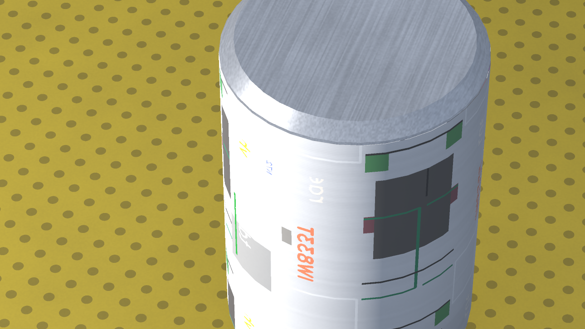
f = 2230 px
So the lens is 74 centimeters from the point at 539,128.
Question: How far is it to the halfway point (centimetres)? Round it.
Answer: 37 centimeters

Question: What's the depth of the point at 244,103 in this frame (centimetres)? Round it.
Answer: about 59 centimeters

